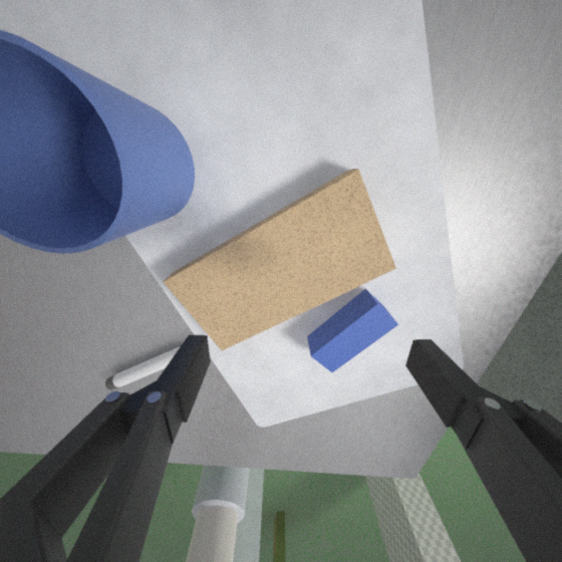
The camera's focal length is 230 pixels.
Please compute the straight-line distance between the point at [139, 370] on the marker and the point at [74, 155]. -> About 22 cm.
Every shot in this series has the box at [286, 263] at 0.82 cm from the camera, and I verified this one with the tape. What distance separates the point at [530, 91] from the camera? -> About 17.7 cm.
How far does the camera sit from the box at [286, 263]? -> Roughly 20.6 cm. The 0.82 cm figure must have the wrong number or unit.
